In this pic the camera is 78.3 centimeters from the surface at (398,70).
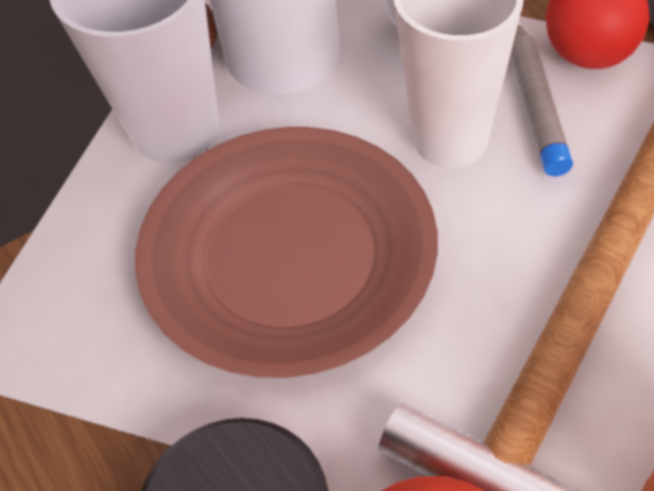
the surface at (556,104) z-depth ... 74.7 centimeters
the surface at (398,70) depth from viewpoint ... 78.3 centimeters
